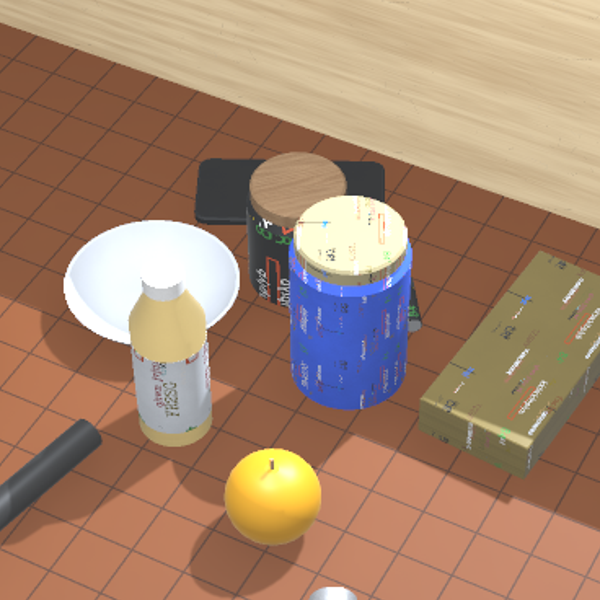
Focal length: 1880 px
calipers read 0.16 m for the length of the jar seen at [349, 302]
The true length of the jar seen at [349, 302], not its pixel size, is 0.16 m.
